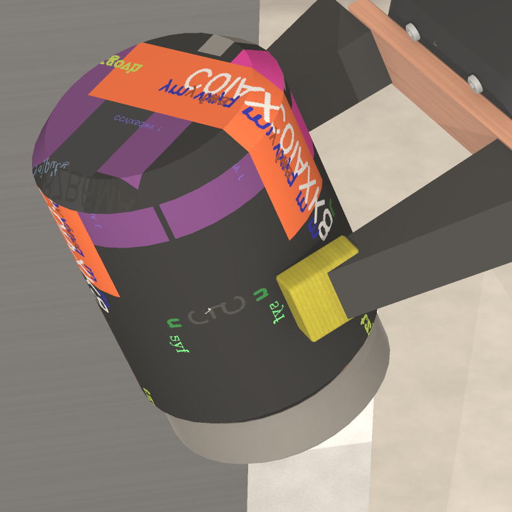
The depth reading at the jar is 0.778 metres.
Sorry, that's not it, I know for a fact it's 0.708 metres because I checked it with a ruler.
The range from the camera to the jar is 0.708 metres.
